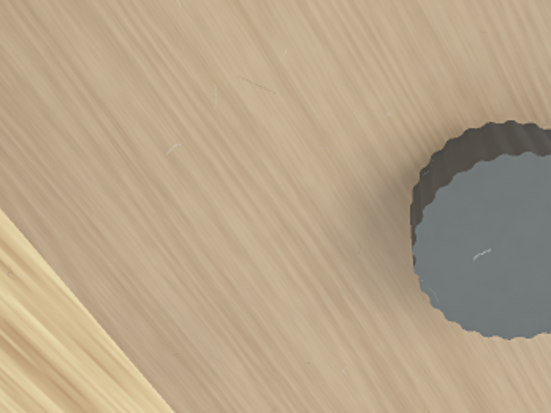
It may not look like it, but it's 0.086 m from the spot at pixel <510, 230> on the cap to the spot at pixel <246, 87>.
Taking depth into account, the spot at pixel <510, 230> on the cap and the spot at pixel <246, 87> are 0.086 m apart.
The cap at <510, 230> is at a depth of 0.179 m.
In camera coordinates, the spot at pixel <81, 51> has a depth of 0.209 m.
